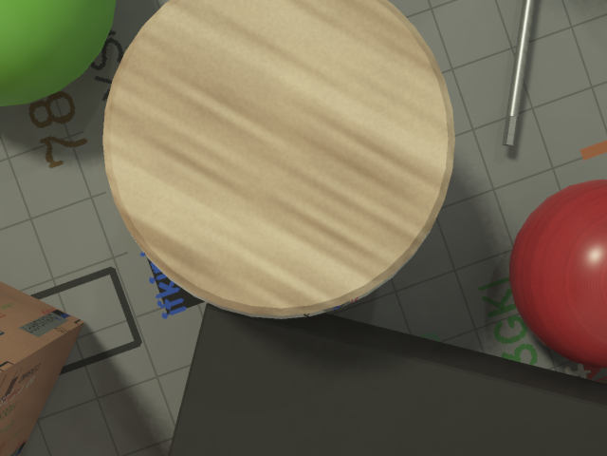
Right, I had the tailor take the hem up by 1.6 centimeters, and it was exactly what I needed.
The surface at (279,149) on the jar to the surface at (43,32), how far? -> 8.9 centimeters
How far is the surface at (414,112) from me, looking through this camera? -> 17.2 centimeters
